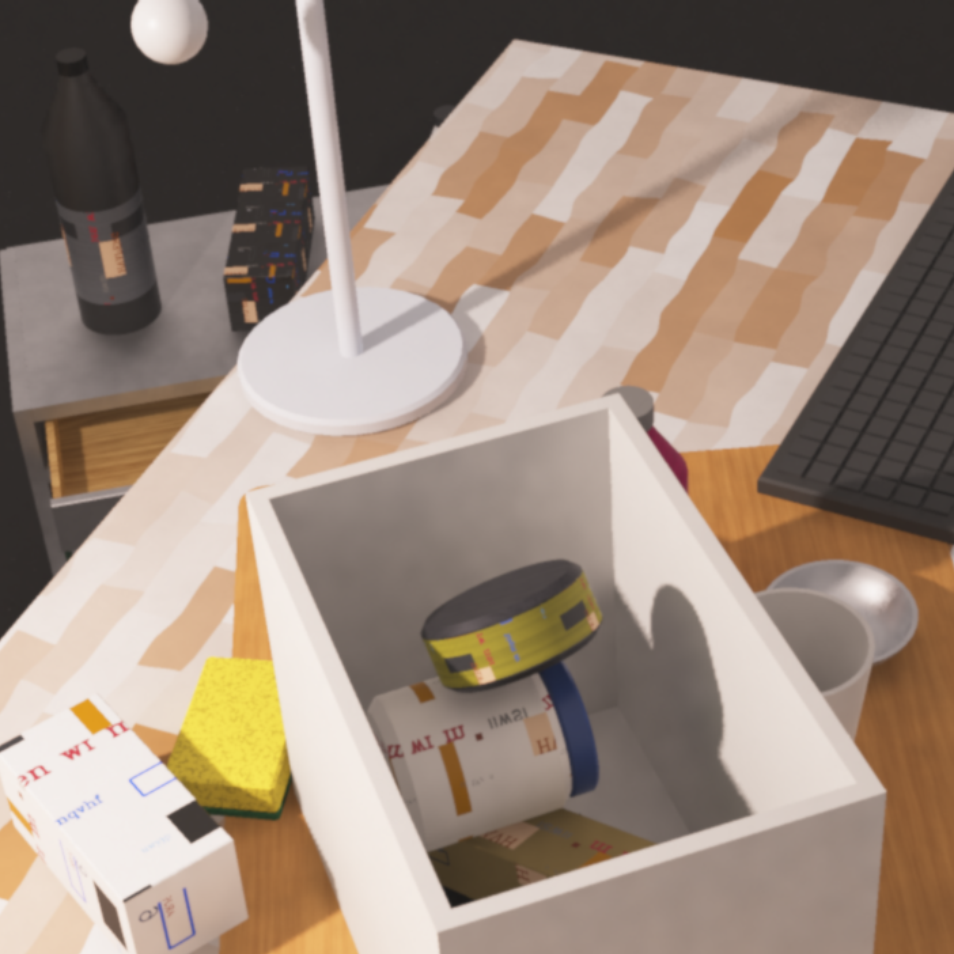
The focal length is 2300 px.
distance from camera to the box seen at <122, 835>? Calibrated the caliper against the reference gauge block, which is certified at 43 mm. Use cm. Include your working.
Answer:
Real span ~ 8.5 cm
Opposite edges: (61, 882), (179, 784)
Span in pixels = sqrt((179 - 61)**2 + (882 - 784)**2) = 153 px
Distance = focal length * real span / span in pixels = 2300 * 8.5 / 153 = 127.8 cm
